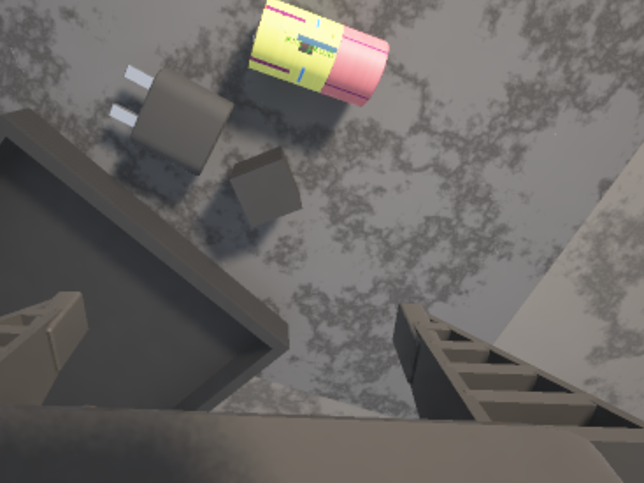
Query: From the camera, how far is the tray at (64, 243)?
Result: 234 millimetres.
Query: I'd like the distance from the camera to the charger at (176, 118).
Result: About 188 millimetres from the camera.
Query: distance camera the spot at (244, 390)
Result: Its depth is about 307 millimetres.
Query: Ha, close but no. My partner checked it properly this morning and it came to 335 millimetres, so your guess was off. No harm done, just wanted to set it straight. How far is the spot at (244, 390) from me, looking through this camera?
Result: The depth is 335 millimetres.
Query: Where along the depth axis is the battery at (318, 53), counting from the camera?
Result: 192 millimetres from the camera.
